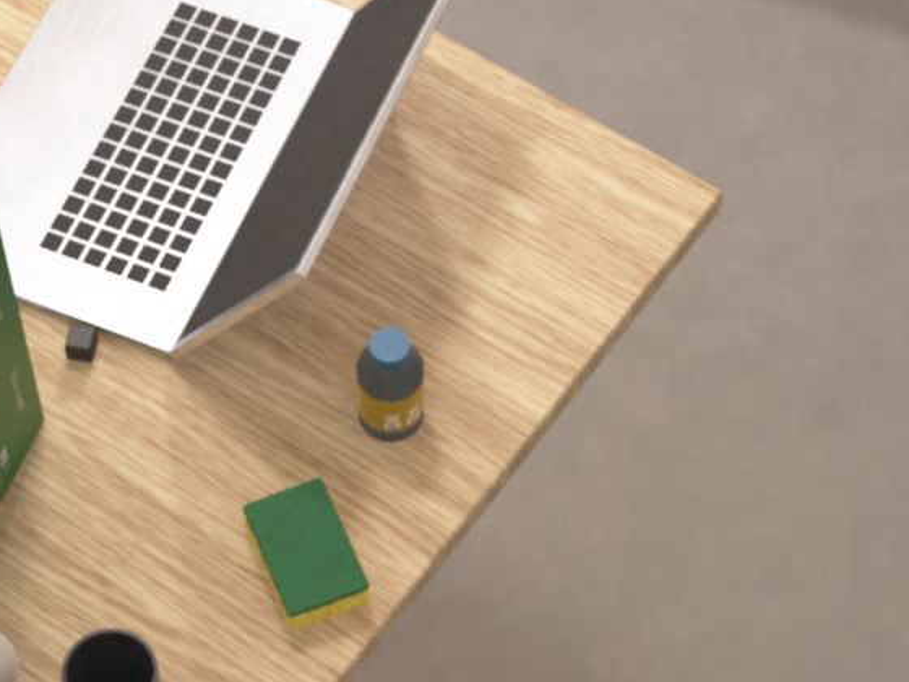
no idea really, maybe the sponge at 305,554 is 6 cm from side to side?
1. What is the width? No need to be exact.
7 cm
